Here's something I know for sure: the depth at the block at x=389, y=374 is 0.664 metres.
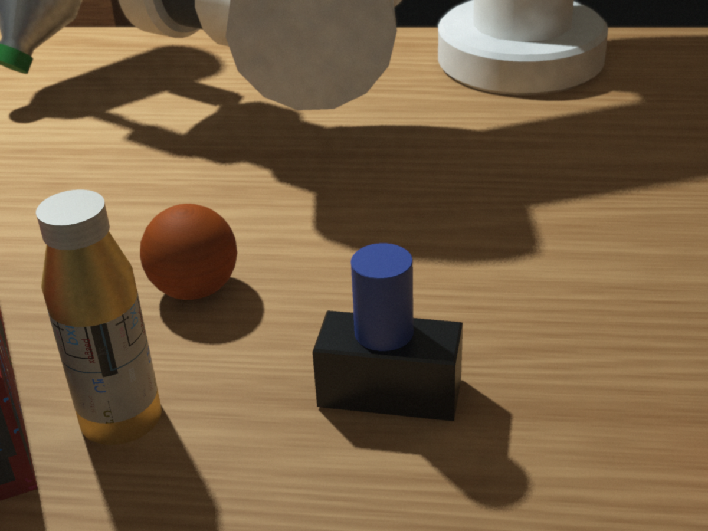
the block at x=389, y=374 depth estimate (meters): 0.664
